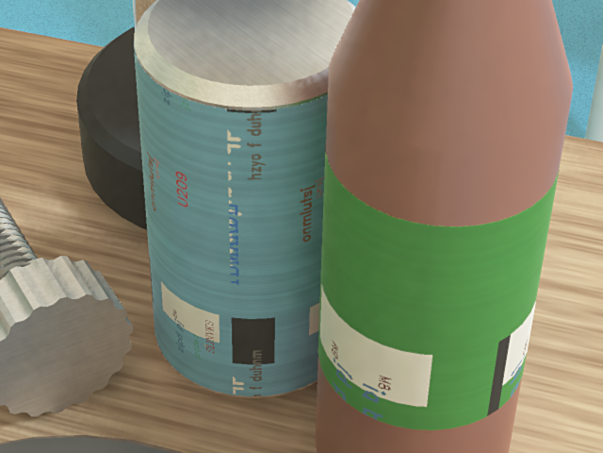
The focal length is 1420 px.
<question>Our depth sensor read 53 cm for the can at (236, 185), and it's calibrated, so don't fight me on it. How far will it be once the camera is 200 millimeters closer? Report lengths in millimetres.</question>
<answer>It works out to 330 millimeters.</answer>
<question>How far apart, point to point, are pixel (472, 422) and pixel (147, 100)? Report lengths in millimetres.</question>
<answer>172 millimeters</answer>
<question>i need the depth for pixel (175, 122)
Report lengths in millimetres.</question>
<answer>The depth is 522 millimeters.</answer>
